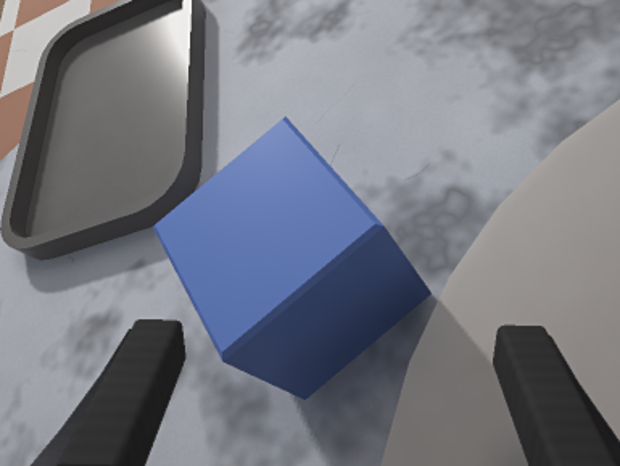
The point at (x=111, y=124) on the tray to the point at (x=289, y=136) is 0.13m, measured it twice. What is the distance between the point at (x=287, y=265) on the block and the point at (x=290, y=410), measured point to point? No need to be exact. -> About 0.05m
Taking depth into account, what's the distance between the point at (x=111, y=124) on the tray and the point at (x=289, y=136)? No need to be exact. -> 0.13m
